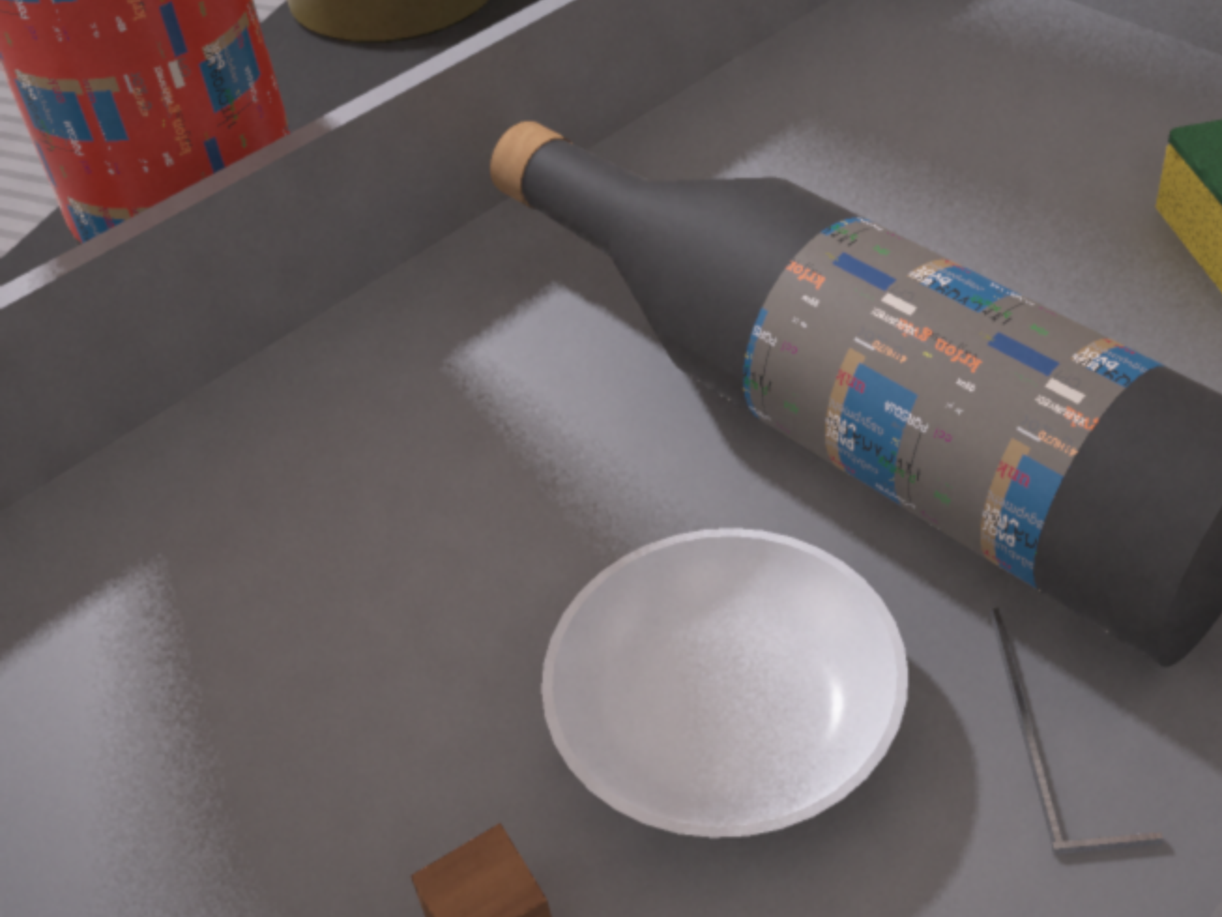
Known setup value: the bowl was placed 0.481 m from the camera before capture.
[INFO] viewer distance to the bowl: 0.481 m
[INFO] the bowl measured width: 0.113 m
